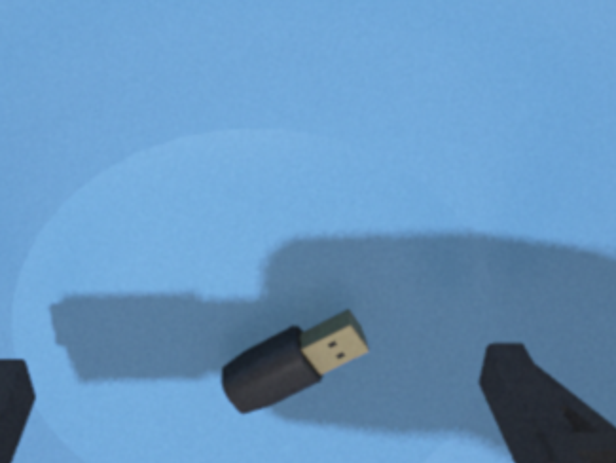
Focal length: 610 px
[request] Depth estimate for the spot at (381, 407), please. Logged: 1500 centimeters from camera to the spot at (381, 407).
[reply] That 1500 centimeters doesn't fit this picture. I'd estimate 15.2 centimeters.
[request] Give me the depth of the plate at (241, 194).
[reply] 12.2 centimeters
